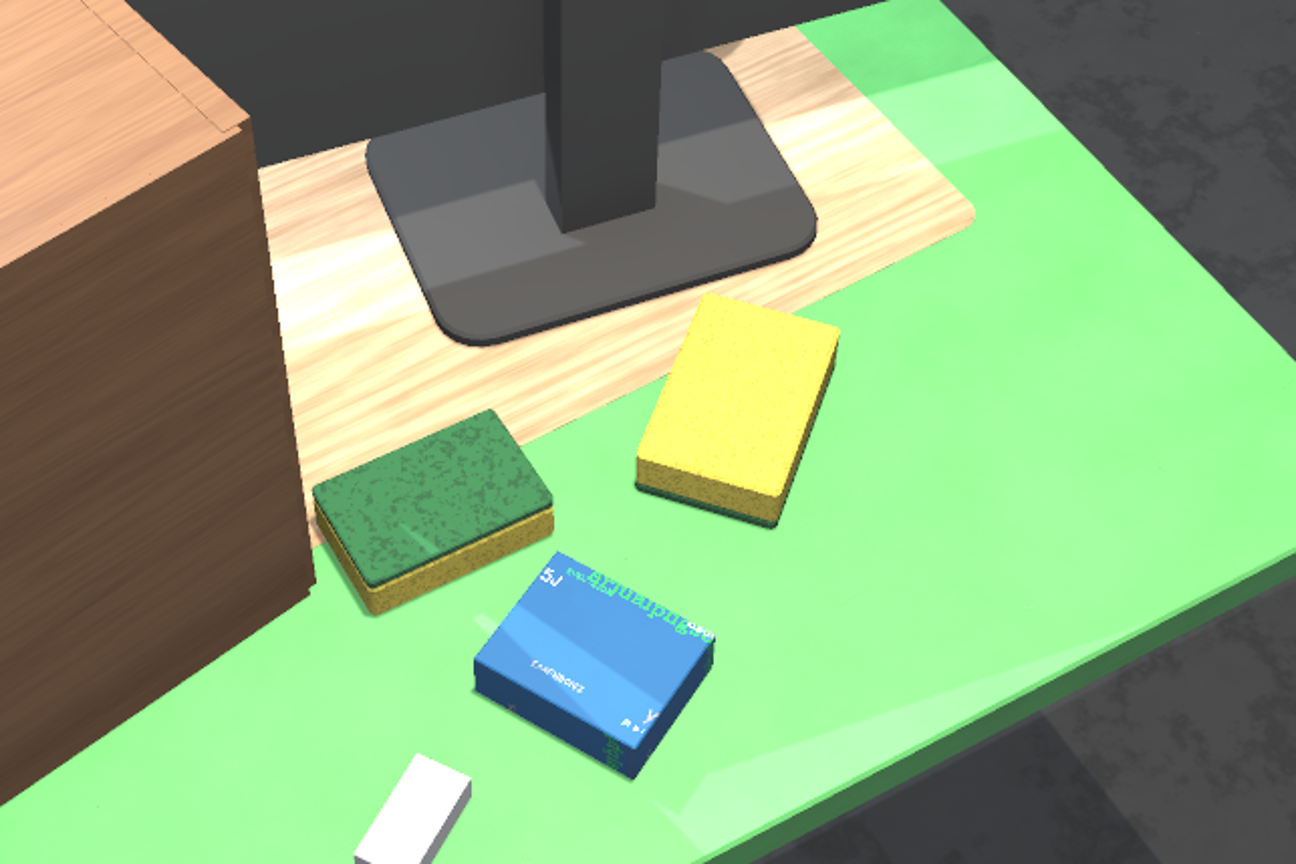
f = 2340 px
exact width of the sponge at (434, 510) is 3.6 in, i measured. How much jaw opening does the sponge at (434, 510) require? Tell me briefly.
3.6 in
